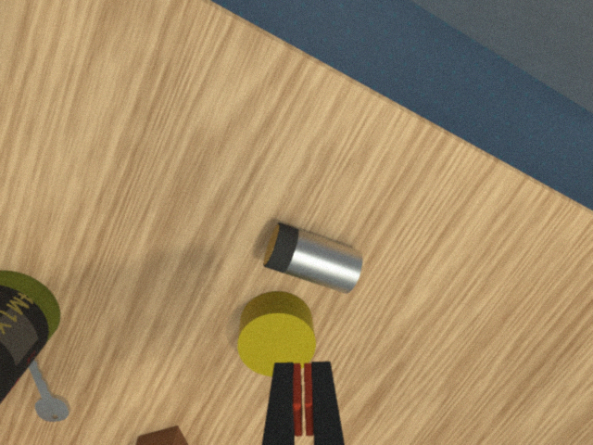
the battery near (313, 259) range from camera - 0.223 meters
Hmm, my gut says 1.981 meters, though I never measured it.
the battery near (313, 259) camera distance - 0.223 meters
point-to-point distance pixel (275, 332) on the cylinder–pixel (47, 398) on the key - 0.164 meters
